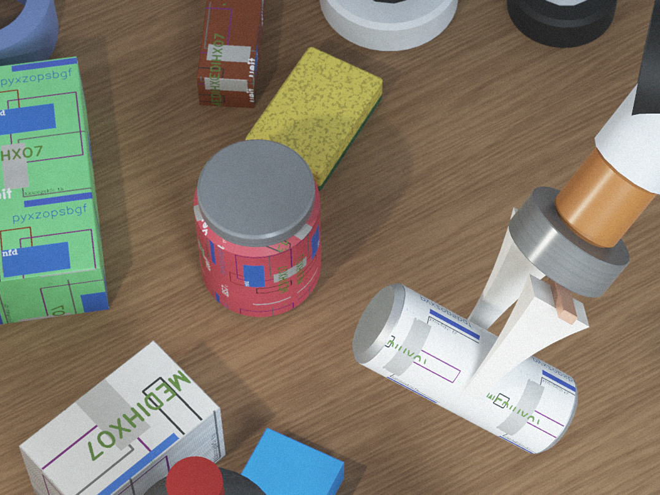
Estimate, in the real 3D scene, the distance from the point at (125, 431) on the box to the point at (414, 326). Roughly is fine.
Approximately 26 centimeters.
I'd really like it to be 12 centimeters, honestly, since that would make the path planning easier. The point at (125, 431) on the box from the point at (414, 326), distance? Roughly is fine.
26 centimeters or so.
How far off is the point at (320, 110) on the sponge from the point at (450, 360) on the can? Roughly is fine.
About 40 centimeters apart.
